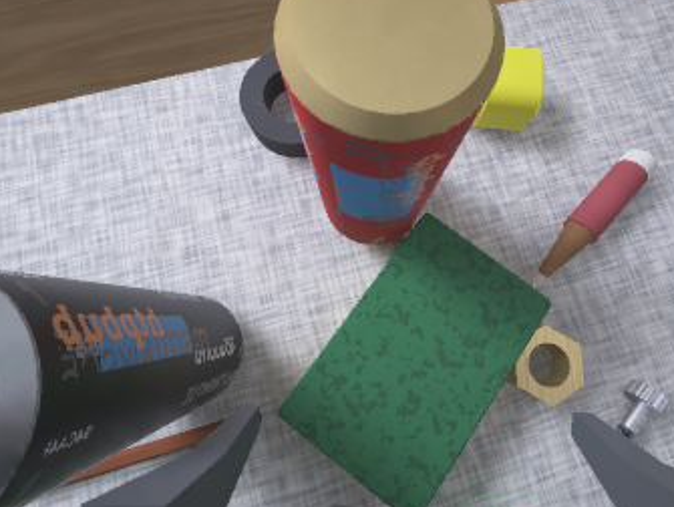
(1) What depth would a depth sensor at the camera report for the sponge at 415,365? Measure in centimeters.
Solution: 16.8cm.
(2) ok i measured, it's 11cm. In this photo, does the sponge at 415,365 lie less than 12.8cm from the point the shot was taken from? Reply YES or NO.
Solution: YES.
